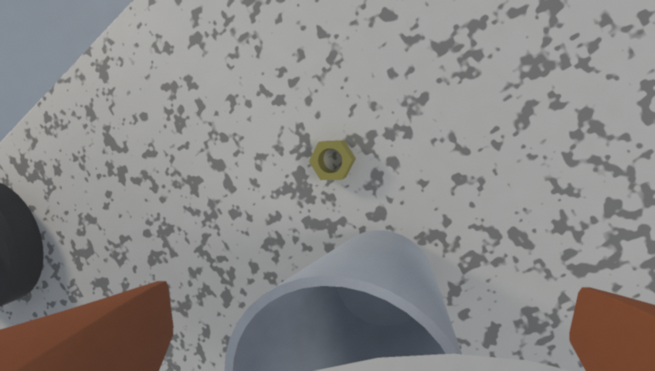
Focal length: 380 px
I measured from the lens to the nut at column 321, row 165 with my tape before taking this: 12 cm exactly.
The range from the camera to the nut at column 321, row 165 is 12 cm.
